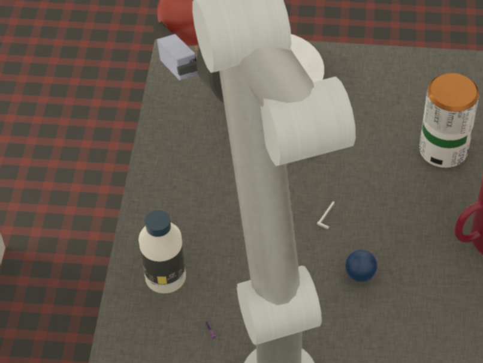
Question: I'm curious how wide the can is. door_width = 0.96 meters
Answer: 0.06 meters

